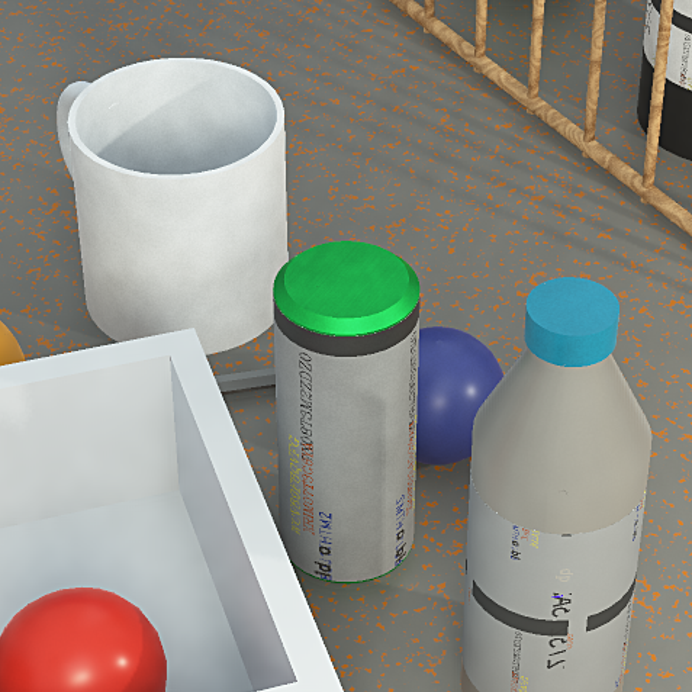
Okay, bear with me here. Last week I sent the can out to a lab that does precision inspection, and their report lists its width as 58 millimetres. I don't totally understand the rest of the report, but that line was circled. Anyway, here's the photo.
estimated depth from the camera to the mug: 1032 millimetres.
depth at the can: 896 millimetres.
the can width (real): 58 millimetres.
